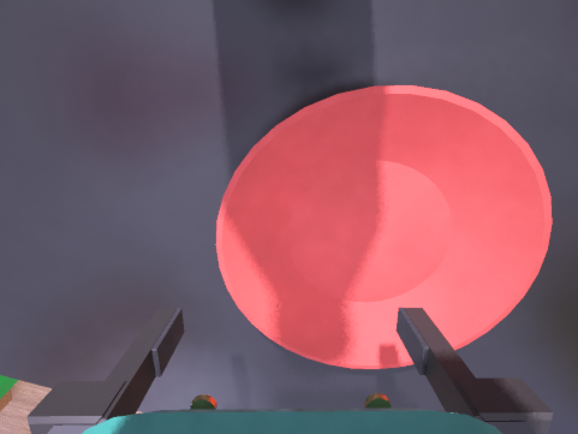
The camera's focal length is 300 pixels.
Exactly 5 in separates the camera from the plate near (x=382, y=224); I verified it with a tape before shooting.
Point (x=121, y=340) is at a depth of 7 in.
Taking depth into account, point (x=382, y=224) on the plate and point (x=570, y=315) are 4 in apart.
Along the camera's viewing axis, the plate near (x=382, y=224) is 5 in out.
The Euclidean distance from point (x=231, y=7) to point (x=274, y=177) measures 2 in.
